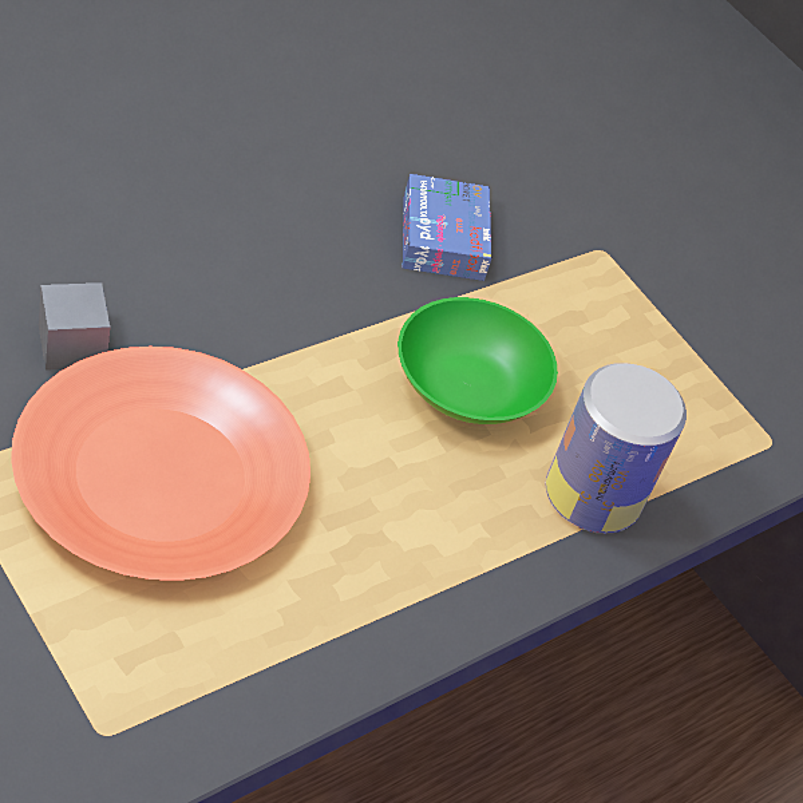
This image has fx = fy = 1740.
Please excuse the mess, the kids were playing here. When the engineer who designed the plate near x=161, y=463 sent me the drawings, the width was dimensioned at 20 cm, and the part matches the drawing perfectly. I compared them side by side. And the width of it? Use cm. 20 cm
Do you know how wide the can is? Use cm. approximately 7.1 cm
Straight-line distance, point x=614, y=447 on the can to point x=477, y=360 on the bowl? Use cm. approximately 18.7 cm
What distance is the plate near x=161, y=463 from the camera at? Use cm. approximately 119.6 cm
